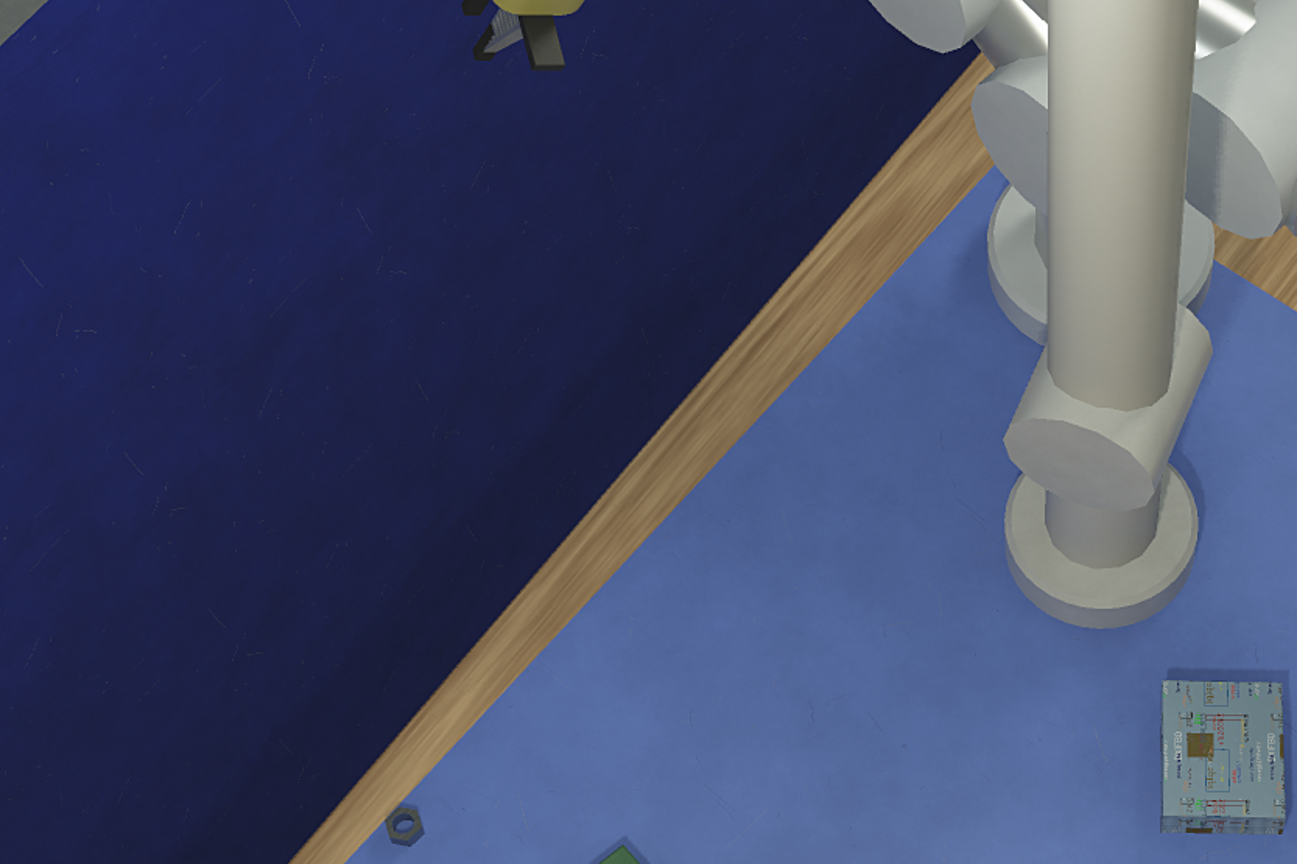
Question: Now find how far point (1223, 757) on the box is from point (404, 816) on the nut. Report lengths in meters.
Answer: 0.48 m

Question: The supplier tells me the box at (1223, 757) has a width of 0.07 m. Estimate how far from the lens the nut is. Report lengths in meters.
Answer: 1.69 m

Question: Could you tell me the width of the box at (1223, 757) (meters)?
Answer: 0.07 m

